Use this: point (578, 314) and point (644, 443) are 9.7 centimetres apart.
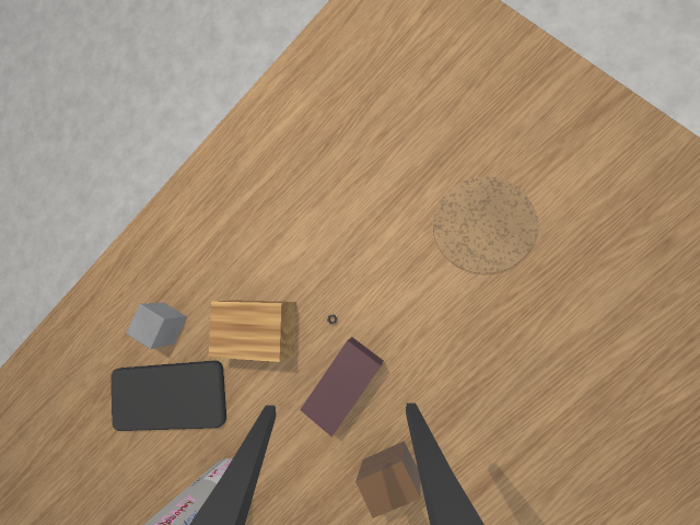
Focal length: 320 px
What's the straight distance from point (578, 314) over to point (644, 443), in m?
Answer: According to the information above, 0.097 m.
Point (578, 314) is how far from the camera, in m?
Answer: Depth: 0.241 m.
